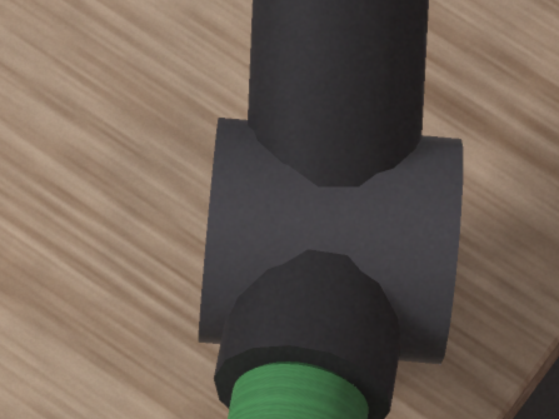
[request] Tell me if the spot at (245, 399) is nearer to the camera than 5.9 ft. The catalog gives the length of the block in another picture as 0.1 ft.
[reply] yes
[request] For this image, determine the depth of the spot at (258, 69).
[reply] 4.1 ft
